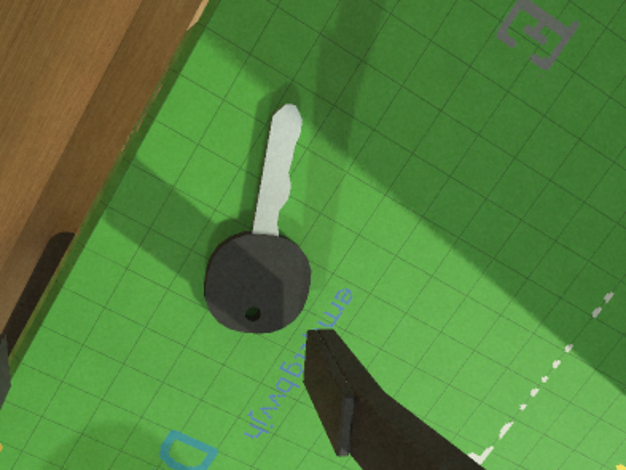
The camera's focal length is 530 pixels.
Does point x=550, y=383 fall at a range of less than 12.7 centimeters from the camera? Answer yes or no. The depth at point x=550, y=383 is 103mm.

Yes.

